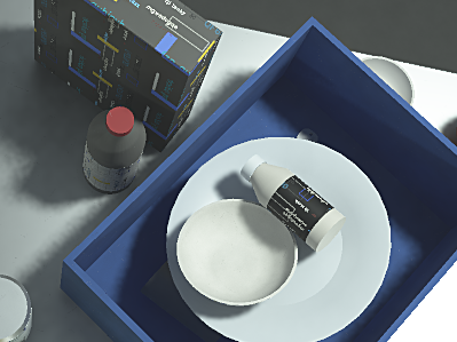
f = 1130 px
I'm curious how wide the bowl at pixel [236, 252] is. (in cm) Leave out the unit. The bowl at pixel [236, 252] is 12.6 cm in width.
12.6

